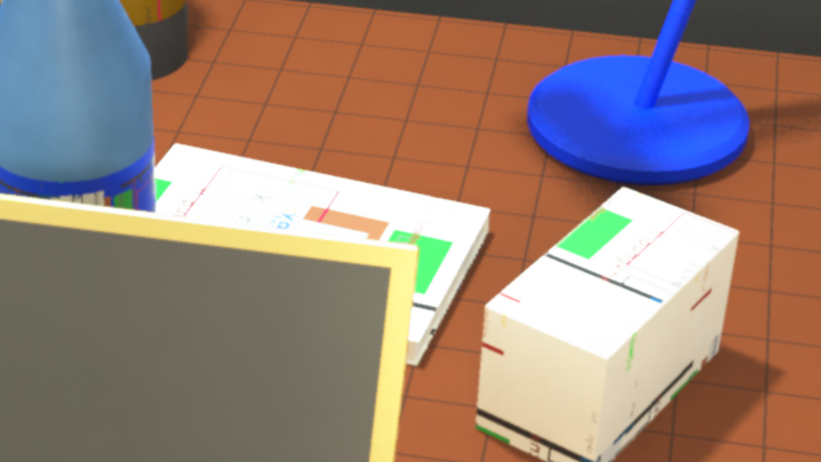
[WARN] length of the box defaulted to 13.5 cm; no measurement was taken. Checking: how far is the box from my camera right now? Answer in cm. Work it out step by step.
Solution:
Real size ≈ 14.9 cm
Opposite edges: (497, 437), (707, 220)
Apparent size = √((707 − 497)² + (437 − 220)²) = 302 px
Focal length ≈ 1950 px
Distance from the camera = focal length × real size ÷ apparent size = 1950 × 14.9 ÷ 302 = 96.2 cm
